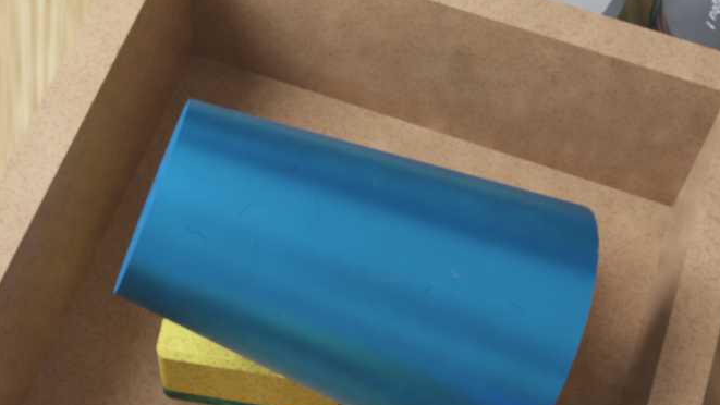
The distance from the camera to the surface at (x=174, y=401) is 47.6 cm.
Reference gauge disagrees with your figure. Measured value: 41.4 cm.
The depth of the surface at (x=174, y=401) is 41.4 cm.
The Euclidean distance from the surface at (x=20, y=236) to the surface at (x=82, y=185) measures 3.7 cm.
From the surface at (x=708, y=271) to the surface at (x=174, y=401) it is 14.5 cm.
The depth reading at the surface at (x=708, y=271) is 37.1 cm.
